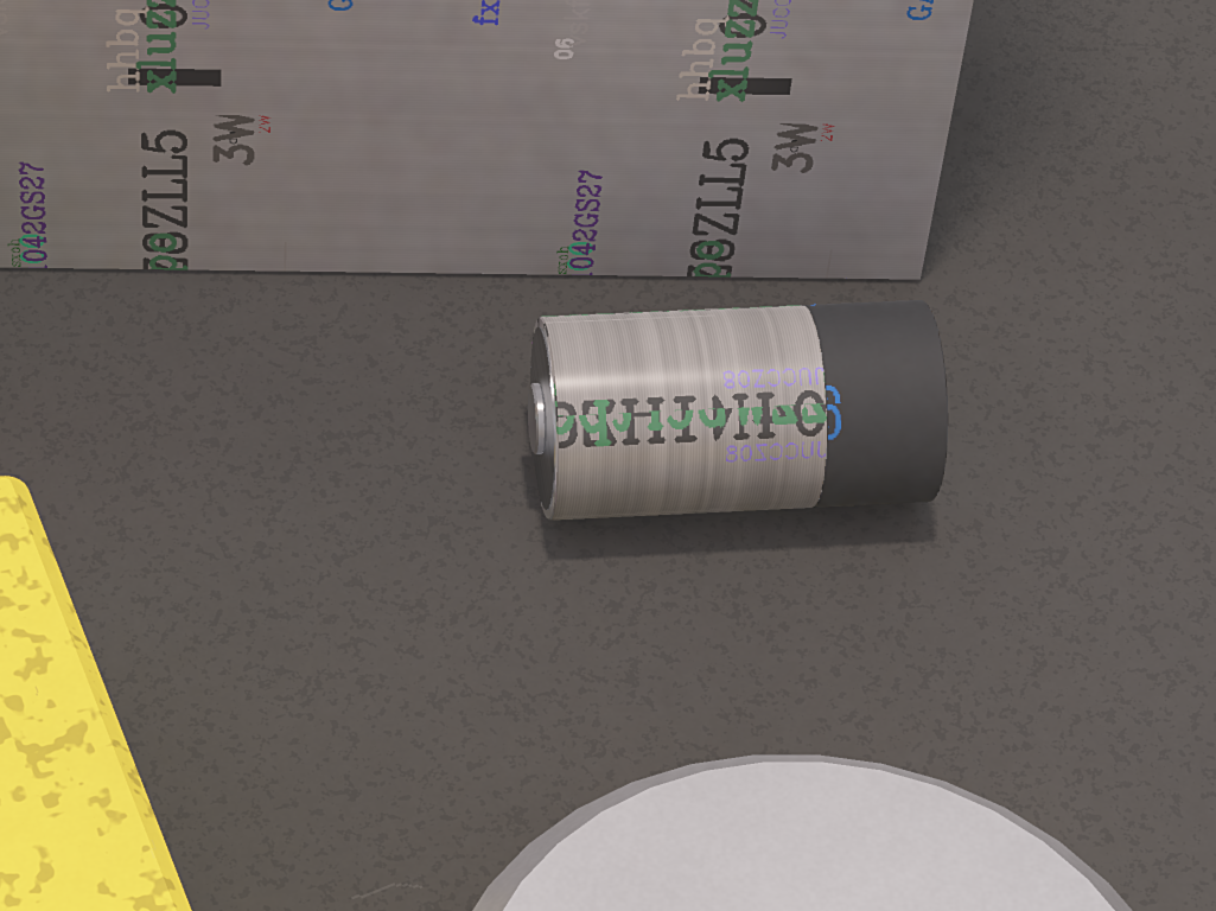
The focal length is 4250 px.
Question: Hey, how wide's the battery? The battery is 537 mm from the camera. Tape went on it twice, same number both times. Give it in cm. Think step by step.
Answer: Distance from the camera ≈ 53.7 cm (given)
Opposite edges: (733, 309), (742, 510)
Span in pixels = sqrt((742 - 733)^2 + (510 - 309)^2) = 201 px
Actual span = distance from the camera * span in pixels / focal length = 53.7 * 201 / 4250 = 2.5 cm
